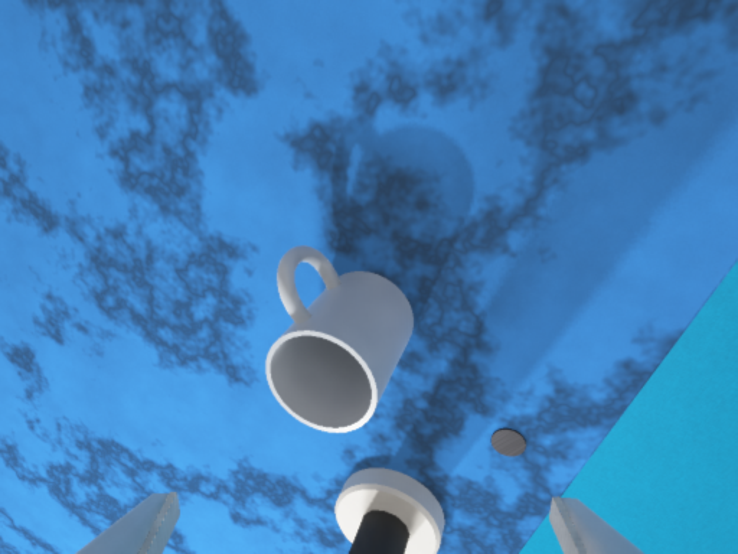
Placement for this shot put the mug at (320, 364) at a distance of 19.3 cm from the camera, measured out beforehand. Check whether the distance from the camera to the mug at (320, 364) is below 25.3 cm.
yes
